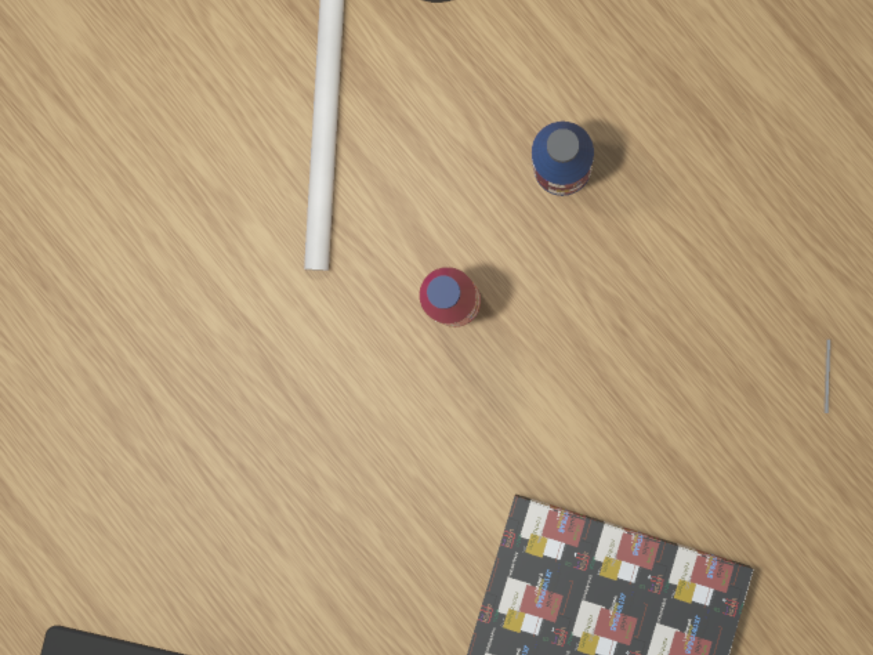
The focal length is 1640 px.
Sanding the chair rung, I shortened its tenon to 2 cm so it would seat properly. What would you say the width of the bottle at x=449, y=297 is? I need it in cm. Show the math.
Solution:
Depth: about 154.0 cm
Endpoints: (427, 275), (471, 319)
Apparent size = sqrt((471 - 427)^2 + (319 - 275)^2) = 62 px
Physical size = depth * apparent size / focal length = 154.0 * 62 / 1640 = 5.8 cm
